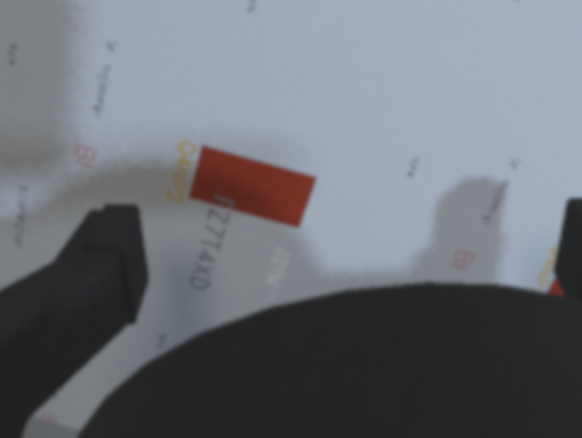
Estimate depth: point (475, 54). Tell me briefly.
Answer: Looks like 145 millimeters.
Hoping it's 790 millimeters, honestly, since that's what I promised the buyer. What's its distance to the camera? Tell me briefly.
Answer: Somewhere near 145 millimeters.
